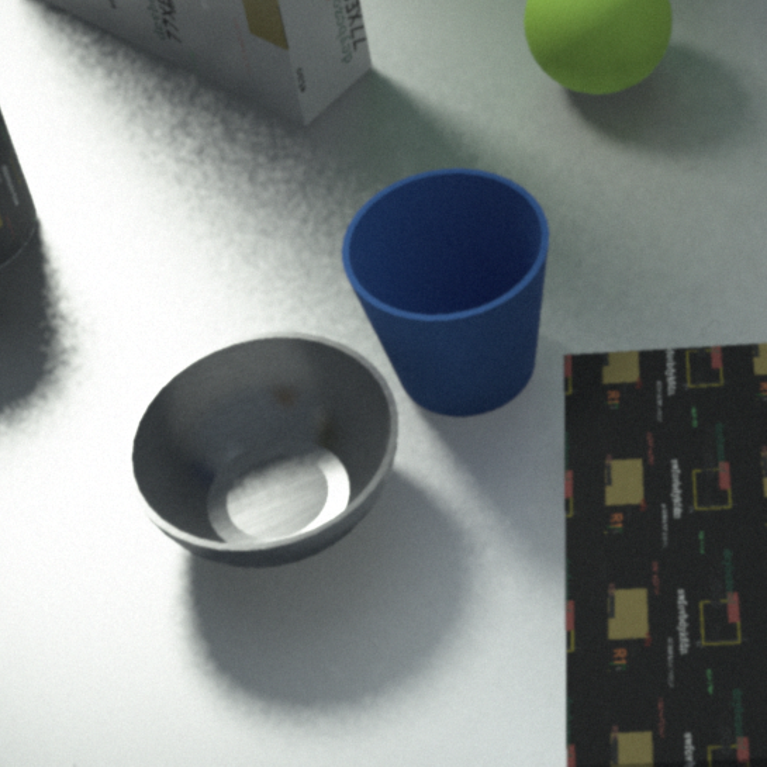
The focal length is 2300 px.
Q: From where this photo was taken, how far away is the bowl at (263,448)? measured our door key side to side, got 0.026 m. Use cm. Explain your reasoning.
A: Physical size ≈ 11.1 cm
Edge pixels: (124, 450), (396, 450)
Apparent size = 396 - 124 = 272 px
Distance from the camera = focal length * physical size / apparent size = 2300 * 11.1 / 272 = 93.9 cm
